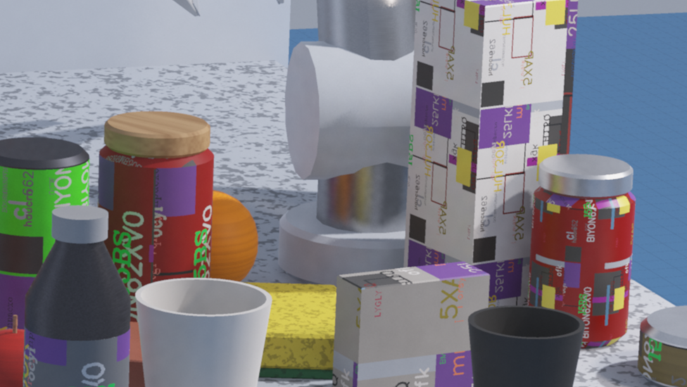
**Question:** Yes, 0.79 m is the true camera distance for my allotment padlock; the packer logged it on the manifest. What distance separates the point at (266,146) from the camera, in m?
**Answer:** 2.83 m

